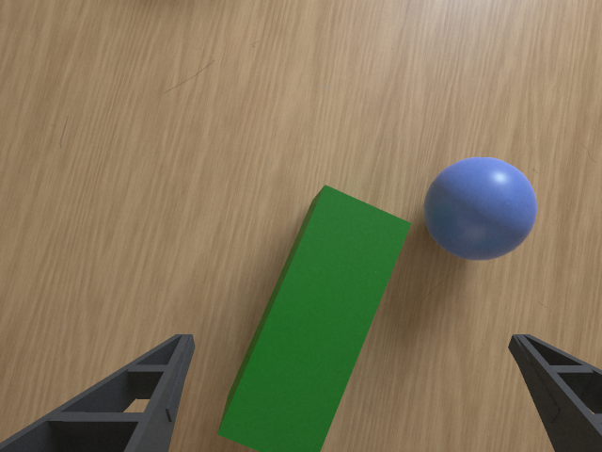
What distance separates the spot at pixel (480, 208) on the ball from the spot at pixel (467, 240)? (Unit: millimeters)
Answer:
14 mm
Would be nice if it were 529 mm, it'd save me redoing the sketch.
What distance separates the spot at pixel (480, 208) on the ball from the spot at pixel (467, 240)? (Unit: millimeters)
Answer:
14 mm
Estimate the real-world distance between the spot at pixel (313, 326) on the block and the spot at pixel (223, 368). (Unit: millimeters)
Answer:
57 mm
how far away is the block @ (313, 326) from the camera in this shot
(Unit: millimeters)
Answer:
137 mm
